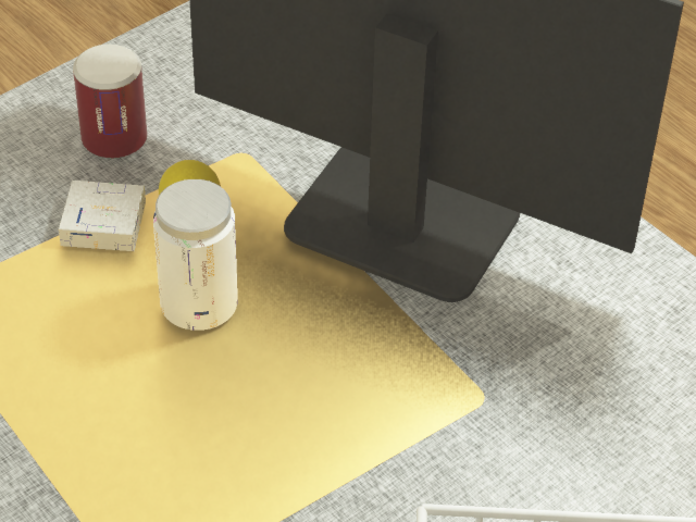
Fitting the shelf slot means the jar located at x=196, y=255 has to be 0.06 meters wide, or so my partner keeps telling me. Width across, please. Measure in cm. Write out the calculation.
Distance ~ 173.8 cm
Opposite edges: (157, 256), (235, 253)
Span in pixels = sqrt((235 - 157)**2 + (256 - 253)**2) = 78 px
Focal length ~ 1770 px
Physical span = distance * span in pixels / focal length = 173.8 * 78 / 1770 = 7.7 cm
